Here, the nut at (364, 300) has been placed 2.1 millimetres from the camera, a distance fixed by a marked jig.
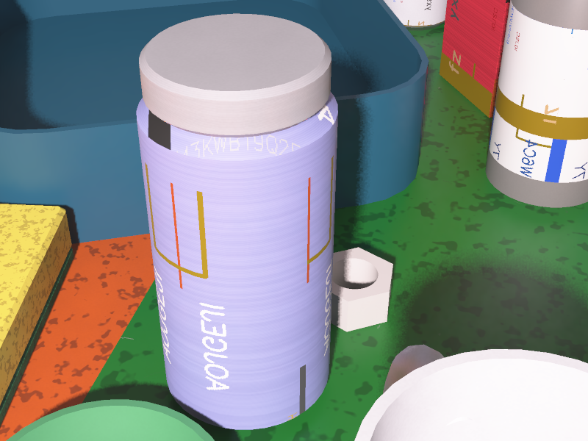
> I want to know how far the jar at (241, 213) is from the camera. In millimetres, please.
approximately 270 millimetres
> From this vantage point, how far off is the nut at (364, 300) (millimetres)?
I think there's been a mix-up: it looks like 369 millimetres, not 2.1 millimetres.
